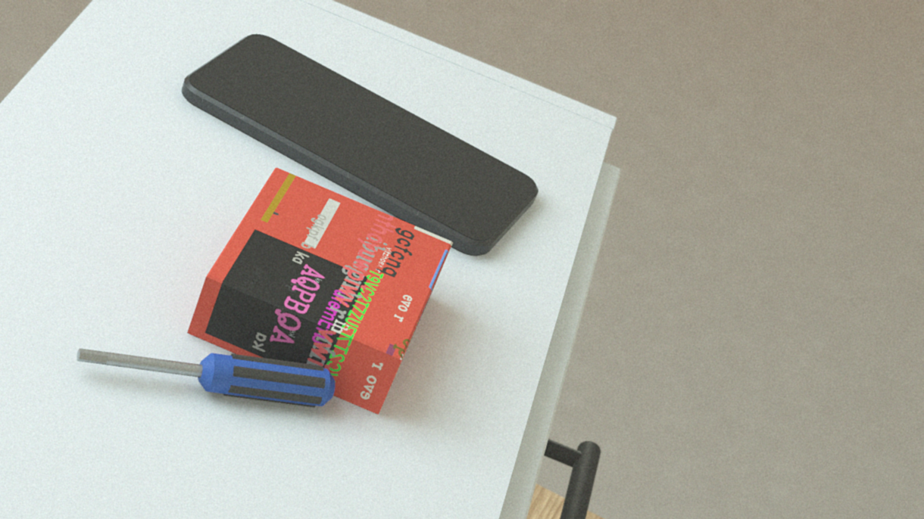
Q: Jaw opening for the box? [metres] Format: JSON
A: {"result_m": 0.077}
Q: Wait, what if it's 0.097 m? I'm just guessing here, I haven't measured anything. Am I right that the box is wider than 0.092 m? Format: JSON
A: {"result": false}
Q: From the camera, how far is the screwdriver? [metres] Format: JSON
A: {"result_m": 0.701}
